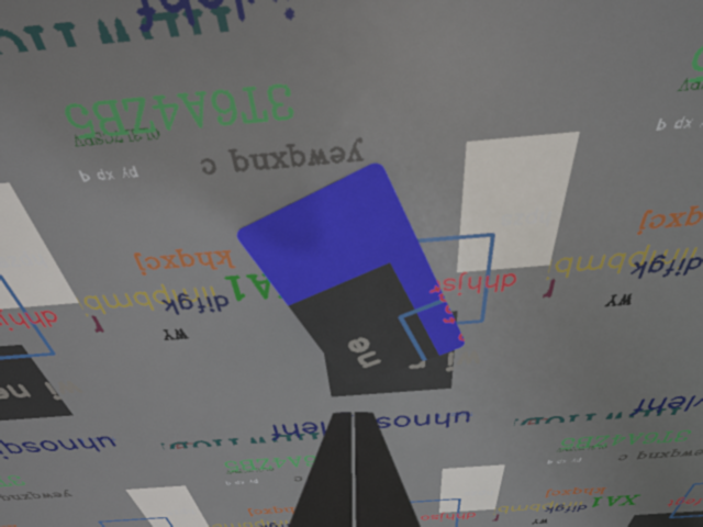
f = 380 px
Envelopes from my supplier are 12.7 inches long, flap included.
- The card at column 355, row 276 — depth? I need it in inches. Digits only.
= 5.4
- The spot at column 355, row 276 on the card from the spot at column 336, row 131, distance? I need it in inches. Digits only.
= 2
